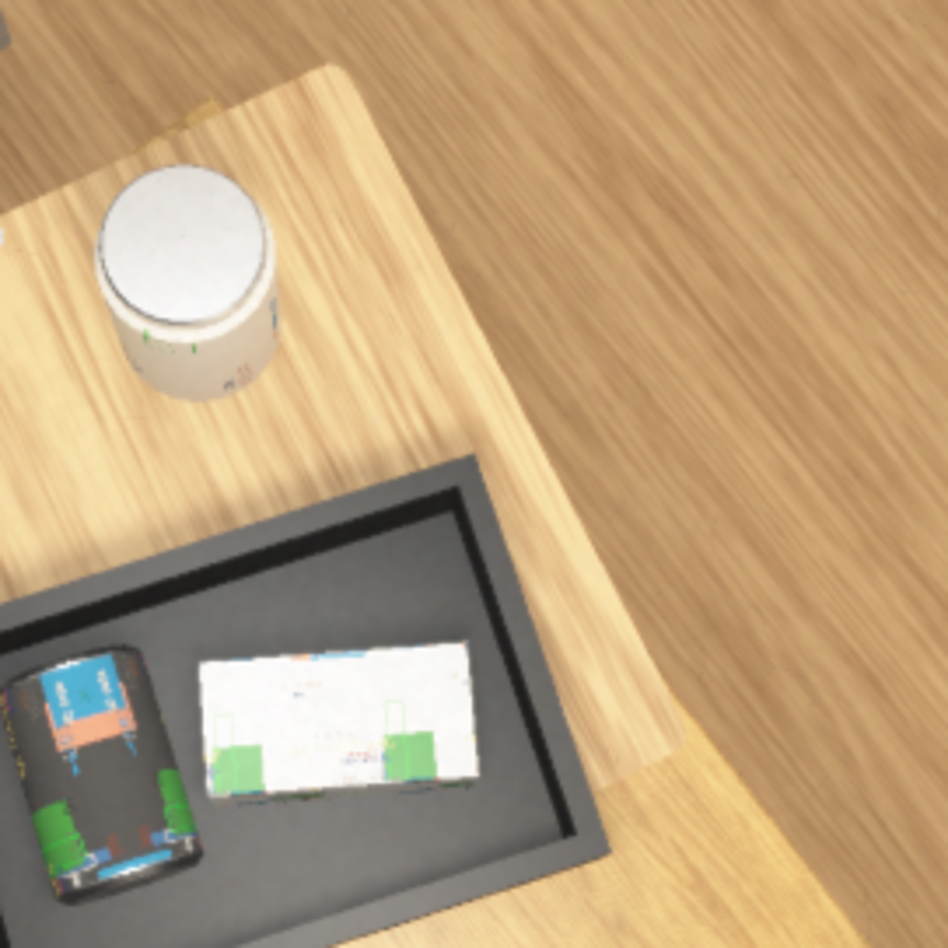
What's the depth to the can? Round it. 124cm
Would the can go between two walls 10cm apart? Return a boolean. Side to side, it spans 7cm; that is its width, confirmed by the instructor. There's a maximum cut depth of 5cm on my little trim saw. true
